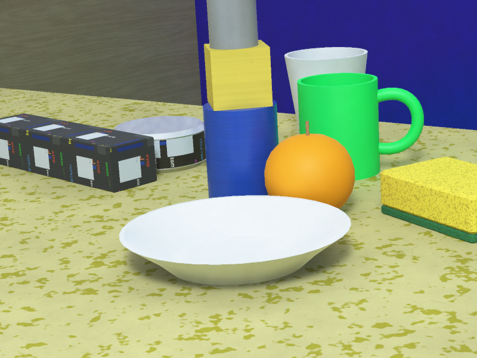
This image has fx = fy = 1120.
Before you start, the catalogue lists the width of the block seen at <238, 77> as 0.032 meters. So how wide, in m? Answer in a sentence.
The span of the block seen at <238, 77> from edge to edge is 0.032 meters.
